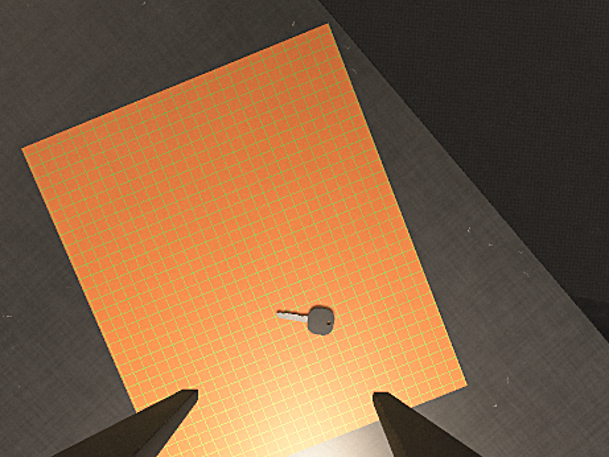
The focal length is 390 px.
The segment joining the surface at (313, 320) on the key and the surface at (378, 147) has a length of 17.8 cm.
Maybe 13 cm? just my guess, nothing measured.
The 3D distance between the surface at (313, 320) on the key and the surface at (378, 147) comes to 17.8 cm.
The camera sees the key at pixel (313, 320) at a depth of 37.4 cm.
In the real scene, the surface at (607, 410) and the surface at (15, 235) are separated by 60.9 cm, point to point.
